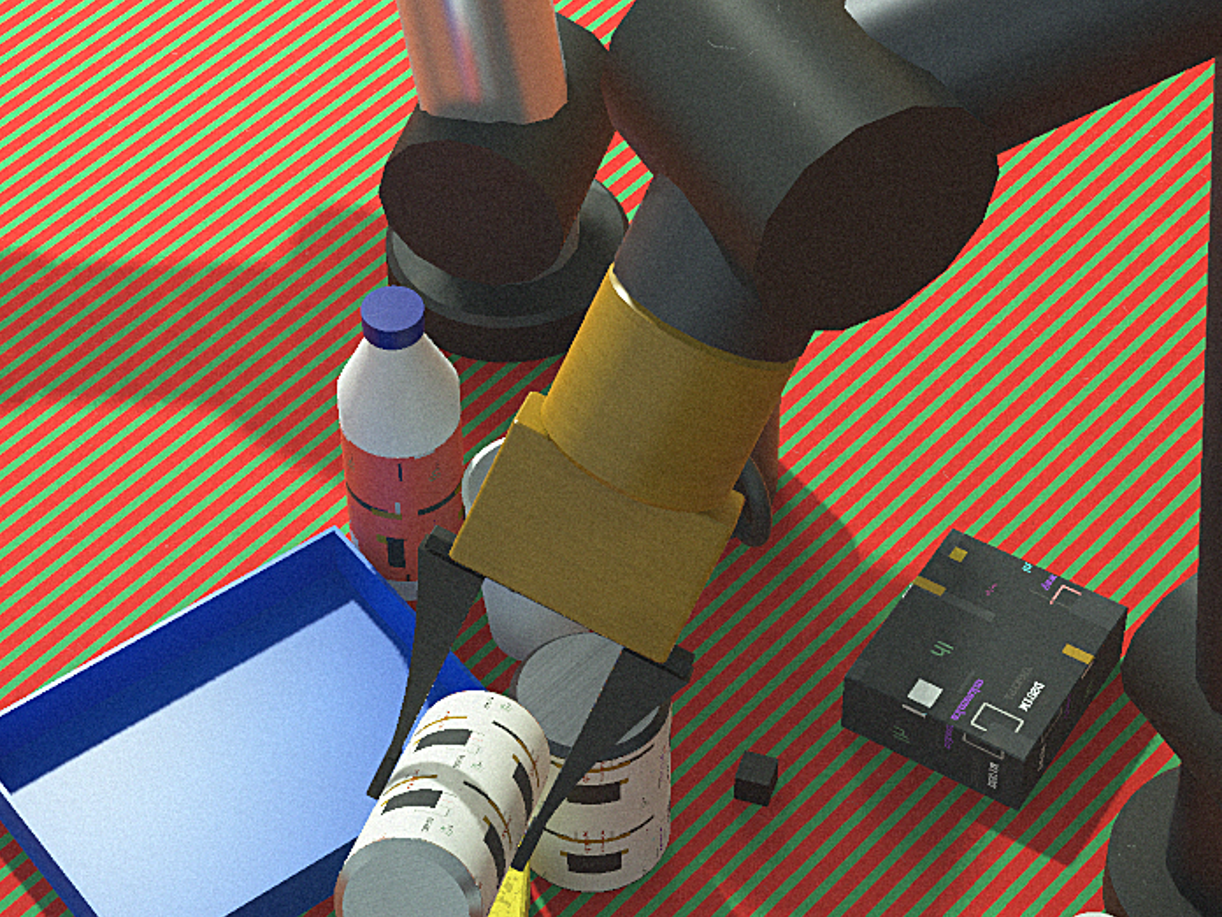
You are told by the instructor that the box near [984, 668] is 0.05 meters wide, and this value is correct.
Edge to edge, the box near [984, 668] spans 0.05 meters.
